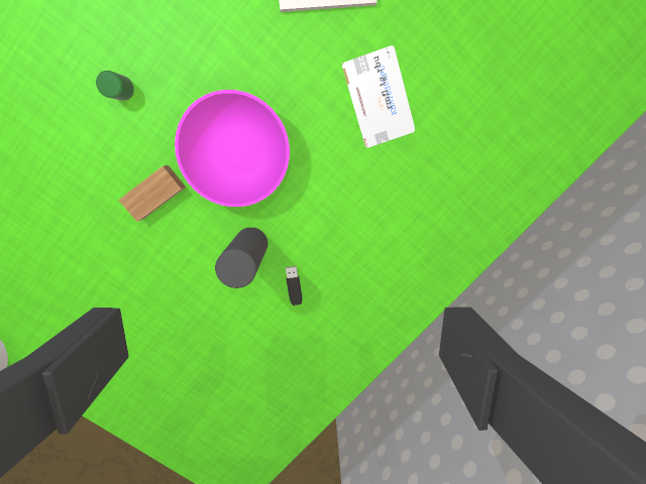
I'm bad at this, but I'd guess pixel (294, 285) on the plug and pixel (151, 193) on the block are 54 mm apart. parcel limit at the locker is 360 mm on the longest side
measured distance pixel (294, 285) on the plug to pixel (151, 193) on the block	179 mm
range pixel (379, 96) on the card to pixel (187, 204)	231 mm
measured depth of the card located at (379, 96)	371 mm
